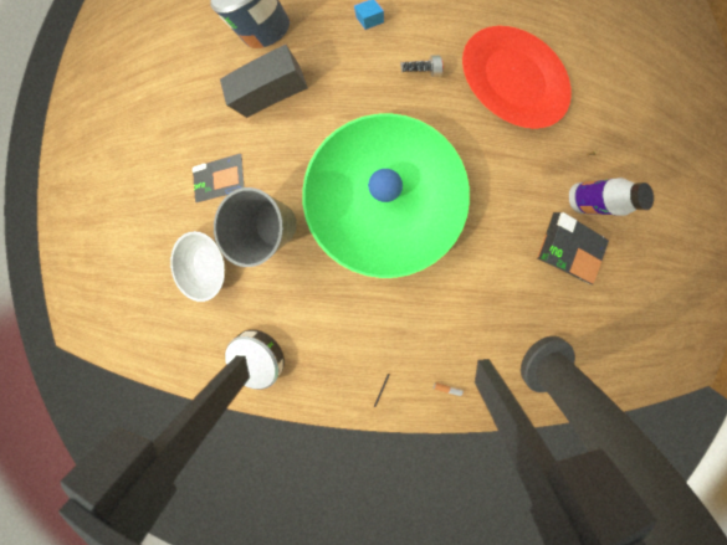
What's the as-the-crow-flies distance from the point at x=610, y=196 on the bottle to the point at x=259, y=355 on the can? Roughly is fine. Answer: 48 cm
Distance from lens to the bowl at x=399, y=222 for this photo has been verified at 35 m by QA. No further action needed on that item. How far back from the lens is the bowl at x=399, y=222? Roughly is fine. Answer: Roughly 35 cm. The 35 m figure must have the wrong number or unit.
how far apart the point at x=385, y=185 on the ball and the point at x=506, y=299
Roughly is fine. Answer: 22 cm
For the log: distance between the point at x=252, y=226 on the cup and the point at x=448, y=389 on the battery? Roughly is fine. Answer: 35 cm
